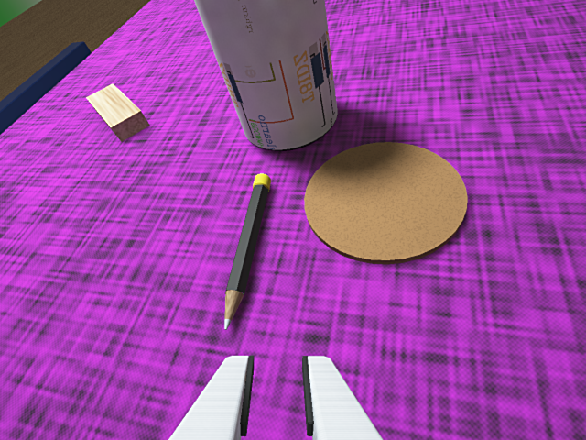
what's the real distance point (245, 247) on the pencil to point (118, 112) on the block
about 0.208 meters
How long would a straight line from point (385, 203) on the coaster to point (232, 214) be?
about 0.096 meters
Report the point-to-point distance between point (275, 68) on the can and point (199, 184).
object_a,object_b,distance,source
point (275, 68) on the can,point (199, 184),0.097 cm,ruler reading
I think there's been a mix-up: it looks like 0.097 meters, not 0.097 cm.
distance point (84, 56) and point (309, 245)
about 2.281 meters
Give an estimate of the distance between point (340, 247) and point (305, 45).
about 0.116 meters
